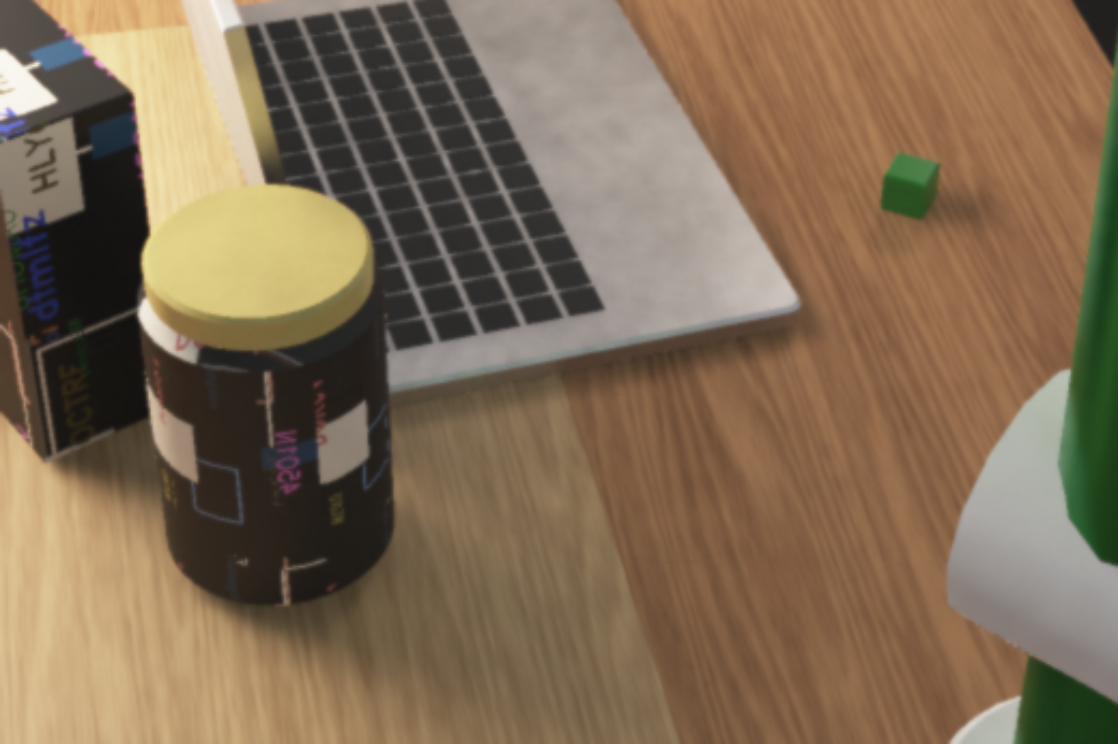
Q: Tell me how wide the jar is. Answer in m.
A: Roughly 0.085 m.
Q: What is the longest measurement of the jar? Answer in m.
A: Estimated 0.157 m.
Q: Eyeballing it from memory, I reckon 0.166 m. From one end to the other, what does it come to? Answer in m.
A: It's 0.157 m long.
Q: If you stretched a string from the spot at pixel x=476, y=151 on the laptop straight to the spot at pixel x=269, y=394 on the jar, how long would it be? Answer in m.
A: Close to 0.306 m.
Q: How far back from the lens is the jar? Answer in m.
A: That's 0.861 m.
